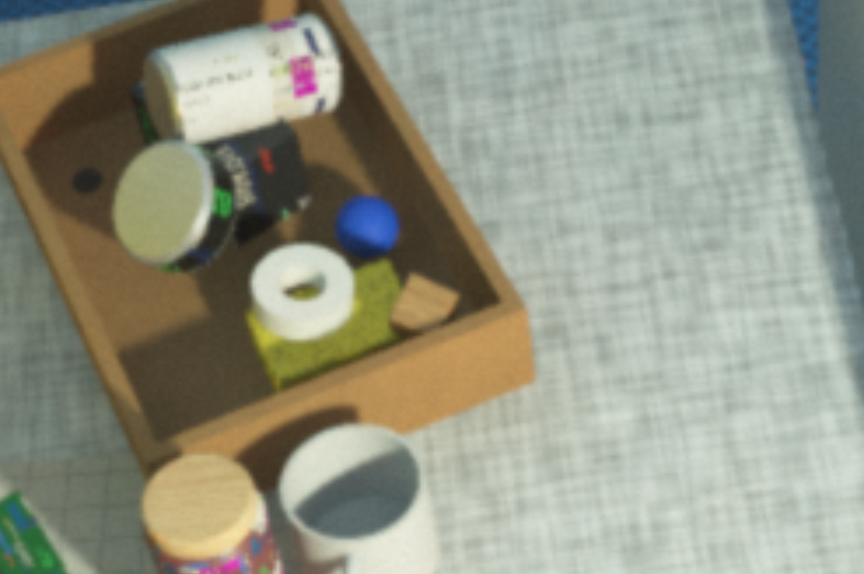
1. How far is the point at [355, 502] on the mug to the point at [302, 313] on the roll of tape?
Around 0.13 m
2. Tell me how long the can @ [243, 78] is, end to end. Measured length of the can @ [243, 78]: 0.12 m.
0.12 m
